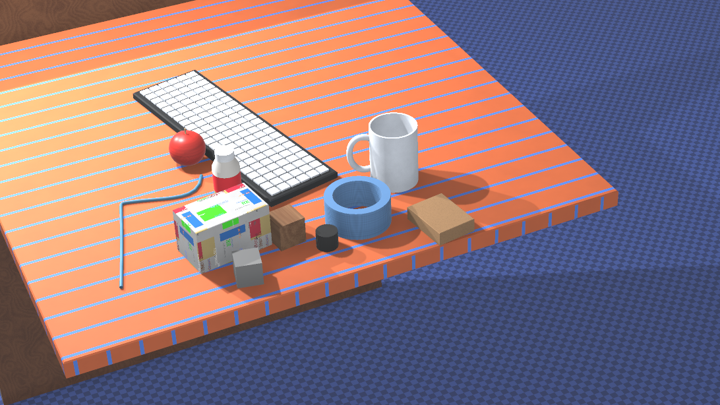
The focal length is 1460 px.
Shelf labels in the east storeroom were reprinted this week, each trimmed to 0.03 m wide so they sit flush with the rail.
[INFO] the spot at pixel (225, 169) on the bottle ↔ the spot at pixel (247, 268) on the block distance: 0.21 m
